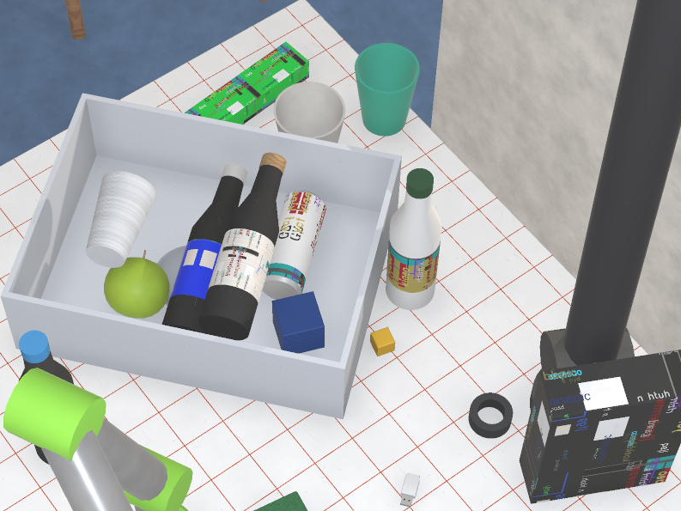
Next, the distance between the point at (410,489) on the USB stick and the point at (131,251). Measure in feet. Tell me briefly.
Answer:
Looks like 1.5 feet.
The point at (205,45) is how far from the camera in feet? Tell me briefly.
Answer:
11 feet, roughly.
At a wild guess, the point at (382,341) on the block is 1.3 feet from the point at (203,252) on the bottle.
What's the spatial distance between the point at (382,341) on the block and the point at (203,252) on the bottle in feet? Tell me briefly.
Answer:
The distance is about 0.8 feet.
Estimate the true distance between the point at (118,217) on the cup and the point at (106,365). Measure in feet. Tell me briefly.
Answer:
About 0.6 feet, straight-line.
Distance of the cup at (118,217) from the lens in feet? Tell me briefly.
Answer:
About 6.4 feet from the camera.
